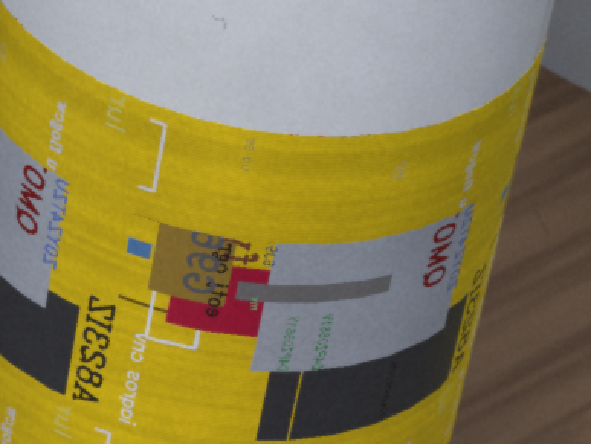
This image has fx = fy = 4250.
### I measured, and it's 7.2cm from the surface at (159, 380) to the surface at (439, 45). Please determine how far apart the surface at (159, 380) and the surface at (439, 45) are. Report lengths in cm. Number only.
7.2

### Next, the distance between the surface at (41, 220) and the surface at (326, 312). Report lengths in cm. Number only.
4.6

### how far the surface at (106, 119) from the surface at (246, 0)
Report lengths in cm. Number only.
3.3

